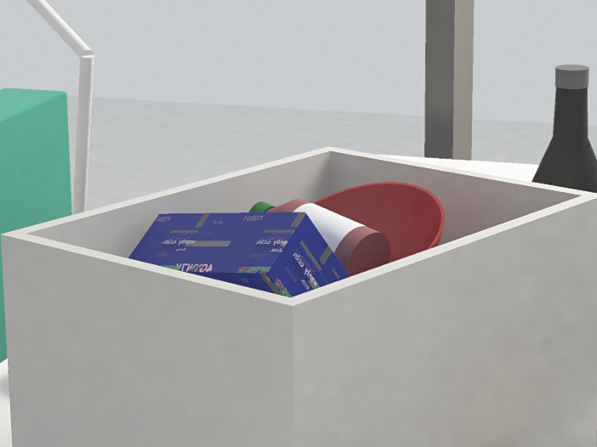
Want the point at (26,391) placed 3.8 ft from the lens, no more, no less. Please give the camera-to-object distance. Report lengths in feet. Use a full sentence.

The camera is separated from the point at (26,391) by 5 ft.

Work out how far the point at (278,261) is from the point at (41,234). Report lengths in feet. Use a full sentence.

The point at (278,261) and the point at (41,234) are 0.7 ft apart.

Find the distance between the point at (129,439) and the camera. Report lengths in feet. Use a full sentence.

The point at (129,439) sits 4.8 ft from the camera.

